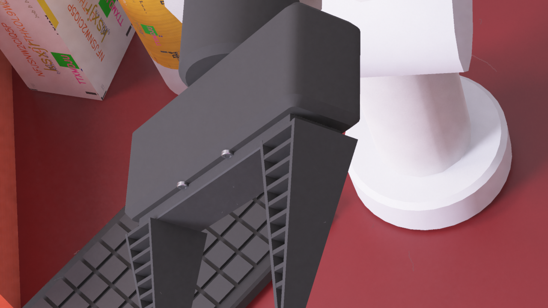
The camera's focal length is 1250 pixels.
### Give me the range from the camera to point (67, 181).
97.9 centimeters

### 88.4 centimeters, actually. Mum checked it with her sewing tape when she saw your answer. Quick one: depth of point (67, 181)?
88.4 centimeters

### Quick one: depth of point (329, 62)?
40.1 centimeters

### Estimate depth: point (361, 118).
80.7 centimeters

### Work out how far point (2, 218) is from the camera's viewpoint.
85 centimeters

